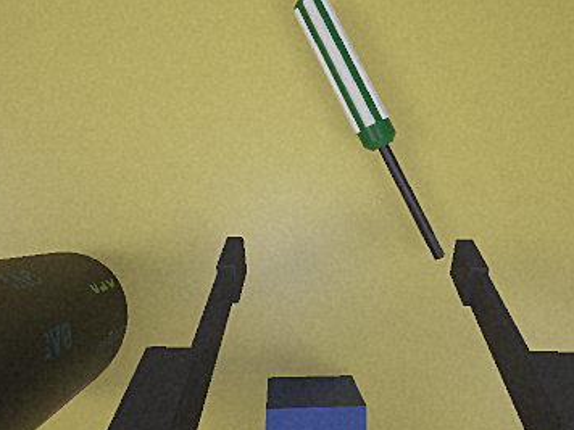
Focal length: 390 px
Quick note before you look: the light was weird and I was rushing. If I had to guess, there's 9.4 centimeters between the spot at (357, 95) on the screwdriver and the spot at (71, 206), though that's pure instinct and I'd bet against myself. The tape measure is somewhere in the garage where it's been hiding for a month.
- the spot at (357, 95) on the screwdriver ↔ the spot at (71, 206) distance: 12.9 centimeters
